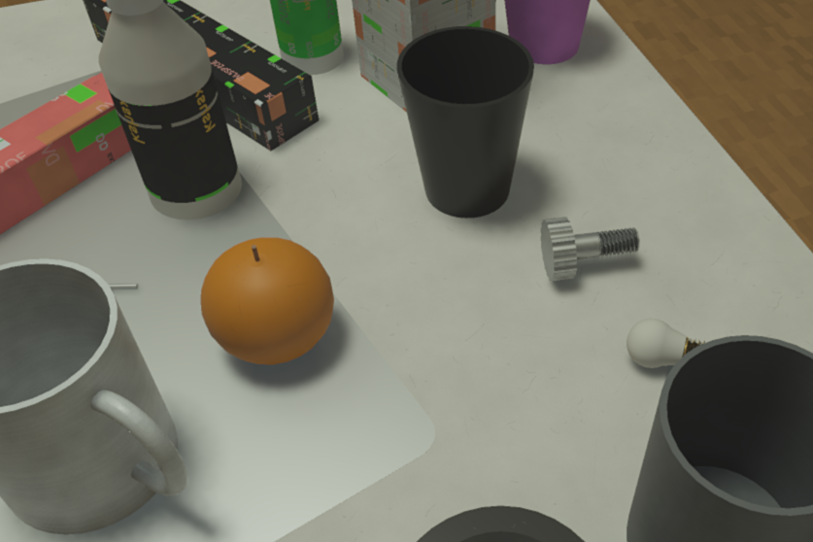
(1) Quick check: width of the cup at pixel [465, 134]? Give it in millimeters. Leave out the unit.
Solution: 71
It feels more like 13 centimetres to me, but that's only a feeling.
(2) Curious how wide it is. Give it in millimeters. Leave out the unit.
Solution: 71
